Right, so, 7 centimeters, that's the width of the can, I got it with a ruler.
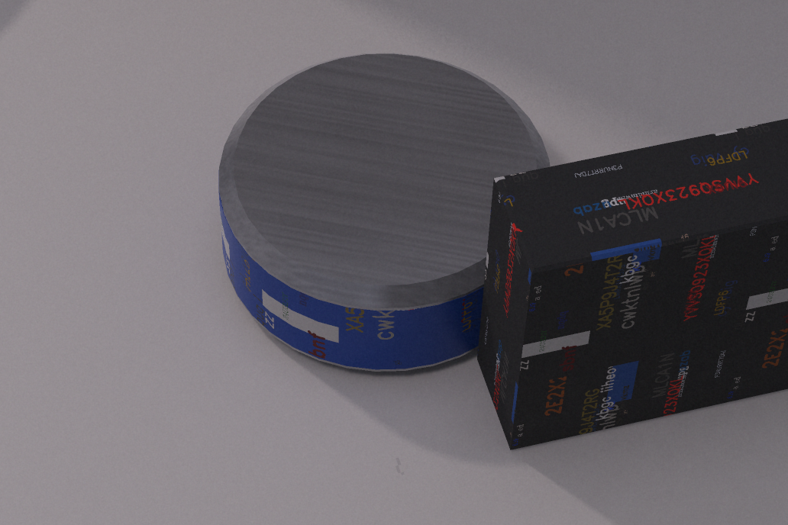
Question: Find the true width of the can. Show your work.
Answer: Real size = 7.0 cm, as given
Answer: 7.0 cm
